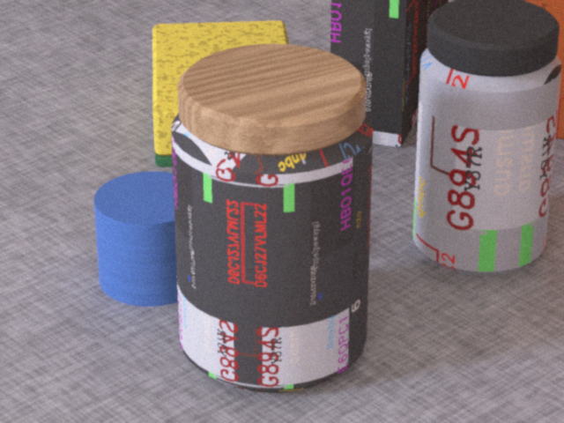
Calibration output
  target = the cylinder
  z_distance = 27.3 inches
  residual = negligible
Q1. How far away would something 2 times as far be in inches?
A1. It works out to 54.6 inches.

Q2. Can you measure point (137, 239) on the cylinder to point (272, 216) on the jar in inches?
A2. Straight line: 4.1 inches.

